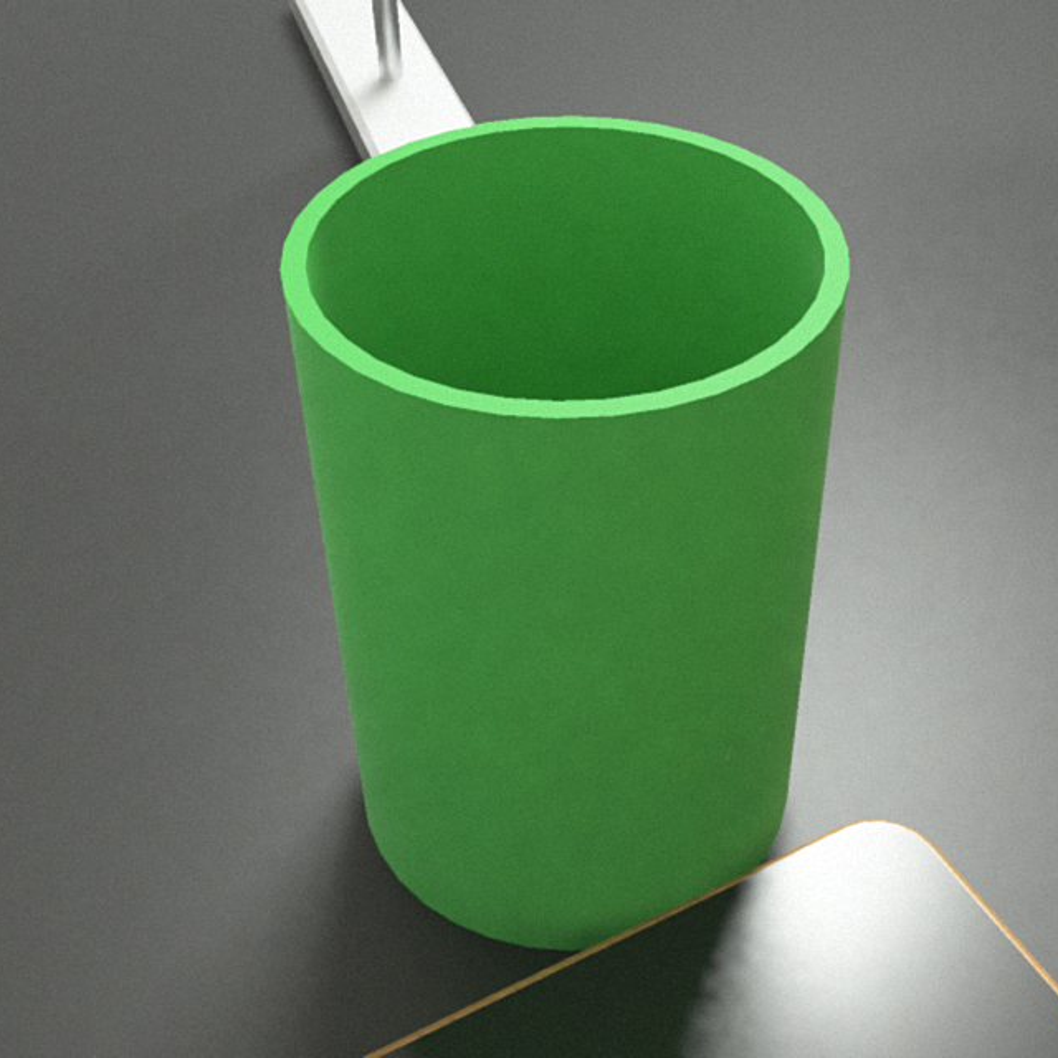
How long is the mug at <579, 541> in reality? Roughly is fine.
12 centimetres.
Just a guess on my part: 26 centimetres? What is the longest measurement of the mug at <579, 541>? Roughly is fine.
12 centimetres.
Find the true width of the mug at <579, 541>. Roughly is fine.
7 centimetres.
